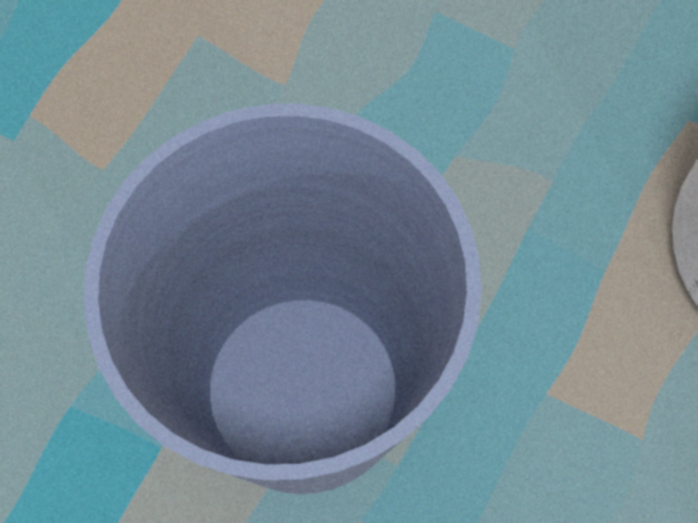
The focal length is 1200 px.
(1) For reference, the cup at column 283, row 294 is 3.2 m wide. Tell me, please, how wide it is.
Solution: It looks closer to 3.2 inches, so I'd double-check that 3.2 m.
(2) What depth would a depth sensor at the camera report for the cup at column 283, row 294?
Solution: around 13.4 inches
